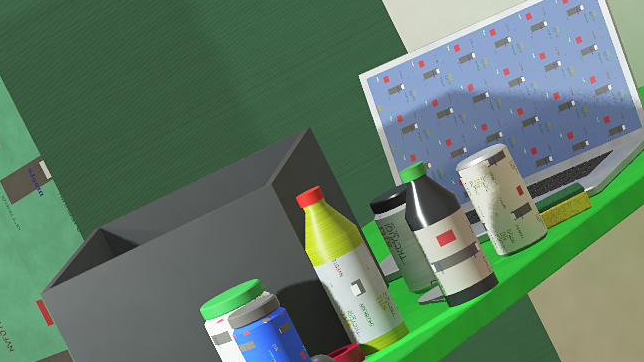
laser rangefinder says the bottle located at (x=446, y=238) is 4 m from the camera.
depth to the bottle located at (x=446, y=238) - 4 m.
